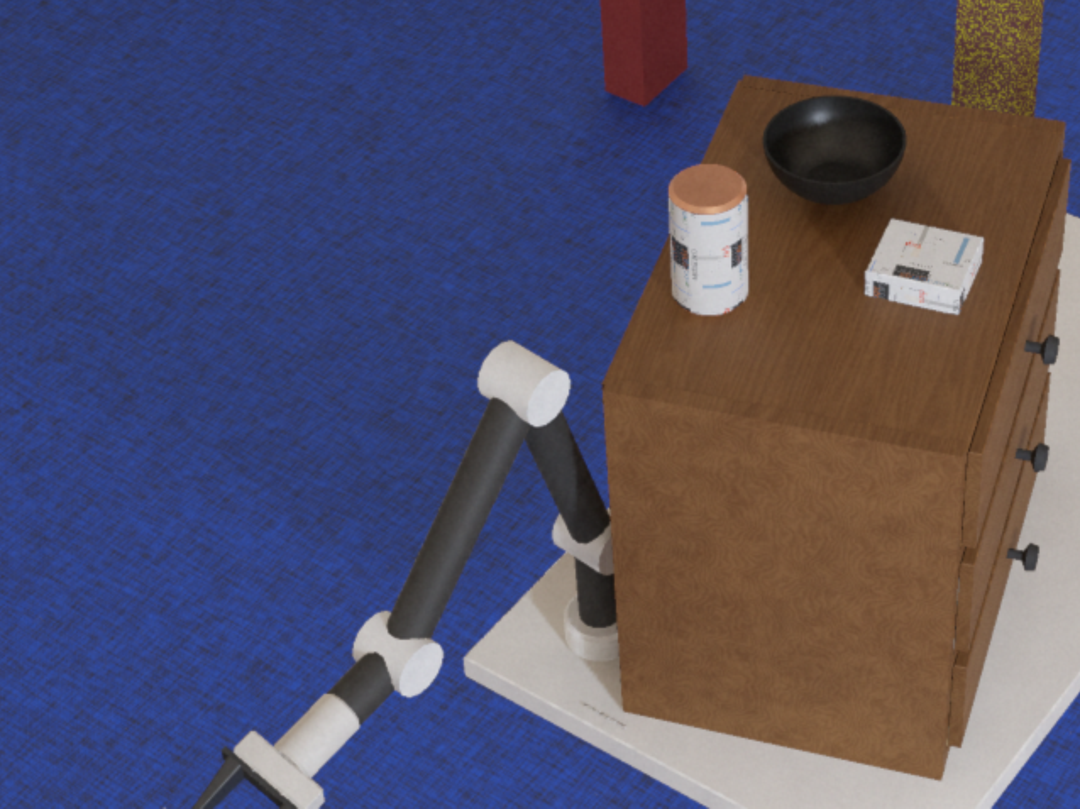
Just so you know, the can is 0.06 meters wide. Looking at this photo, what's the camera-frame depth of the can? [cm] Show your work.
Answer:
True size: about 6.0 cm (as stated)
Edges: (671, 241), (748, 238)
Size in pixels = sqrt((748 - 671)^2 + (241 - 238)^2) = 77 px
Focal length: about 2680 px
Distance from the camera = focal length * true size / size in pixels = 2680 * 6.0 / 77 = 208.8 cm
